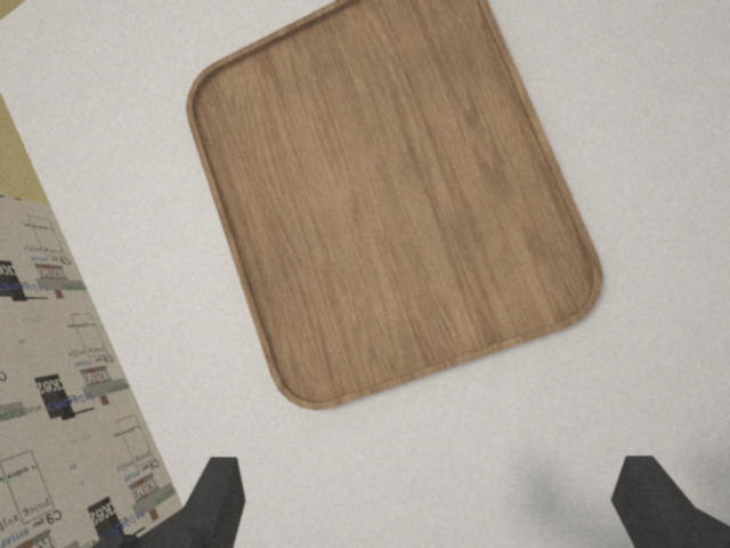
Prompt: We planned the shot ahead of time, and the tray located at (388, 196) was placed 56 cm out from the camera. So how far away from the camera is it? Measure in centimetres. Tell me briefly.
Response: Relative to the camera, the tray located at (388, 196) sits at a depth of 56cm.

